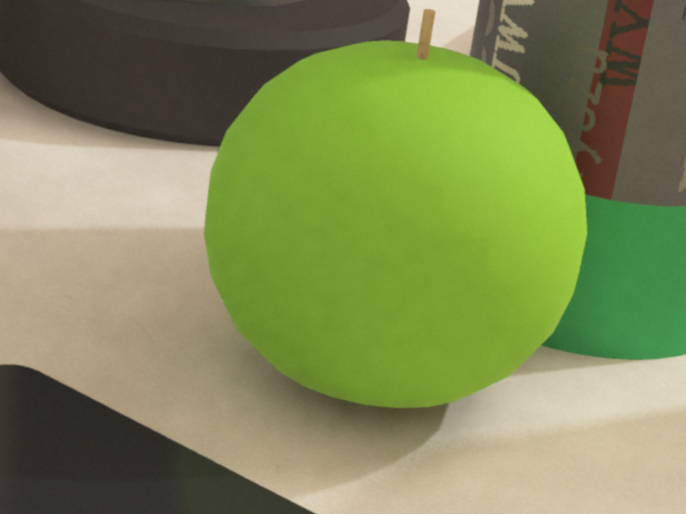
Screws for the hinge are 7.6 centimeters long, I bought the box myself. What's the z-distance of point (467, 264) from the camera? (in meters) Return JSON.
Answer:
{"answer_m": 0.352}
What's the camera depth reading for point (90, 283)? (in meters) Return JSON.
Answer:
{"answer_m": 0.428}
